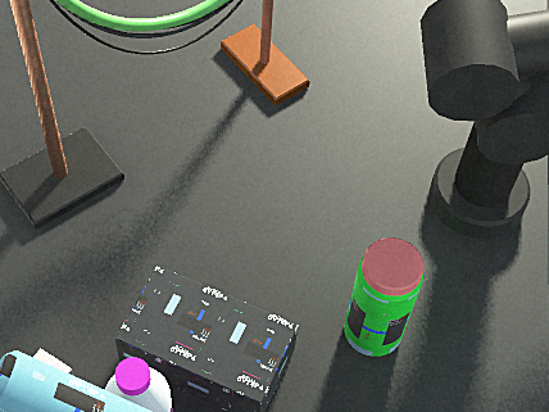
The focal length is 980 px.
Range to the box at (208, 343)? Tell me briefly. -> I'd estimate 98 cm.
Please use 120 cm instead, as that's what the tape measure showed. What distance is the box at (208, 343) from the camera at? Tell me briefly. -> That's 120 cm.
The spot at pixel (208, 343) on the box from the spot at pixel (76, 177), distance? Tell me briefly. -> It comes to 35 cm.
